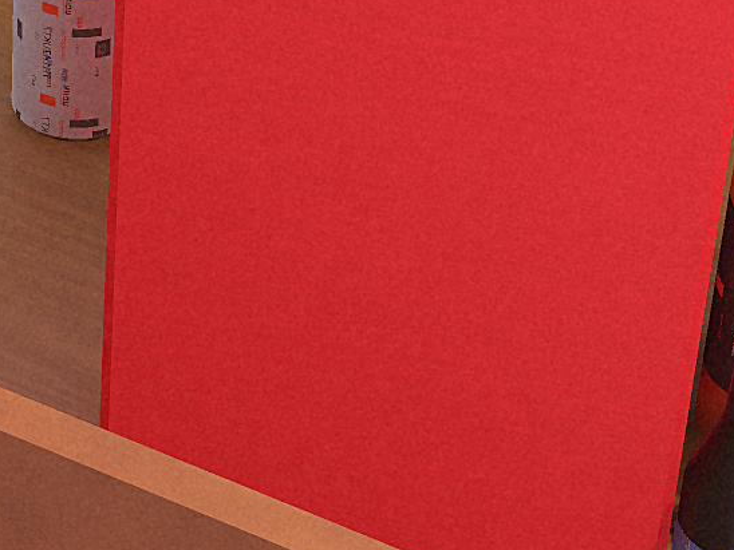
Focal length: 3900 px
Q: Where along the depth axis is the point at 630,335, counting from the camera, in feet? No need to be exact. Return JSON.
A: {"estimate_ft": 6}
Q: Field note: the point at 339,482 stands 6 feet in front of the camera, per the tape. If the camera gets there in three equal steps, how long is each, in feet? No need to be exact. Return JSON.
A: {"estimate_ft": 2}
